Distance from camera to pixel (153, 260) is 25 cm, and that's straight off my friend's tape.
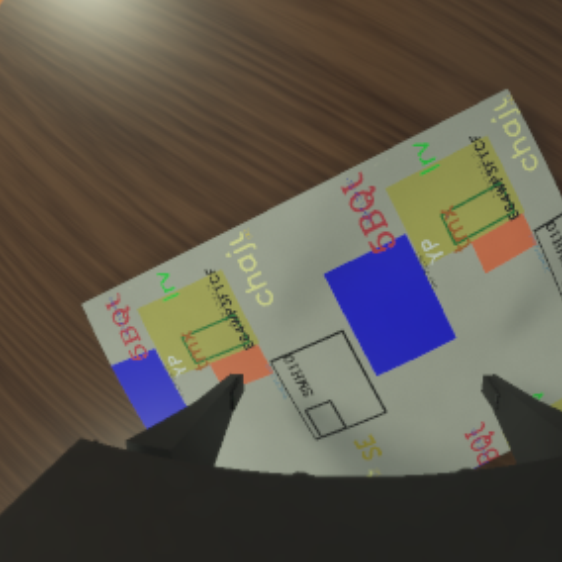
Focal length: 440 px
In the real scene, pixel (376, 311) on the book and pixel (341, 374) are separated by 4 cm, point to point.
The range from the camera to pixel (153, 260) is 25 cm.
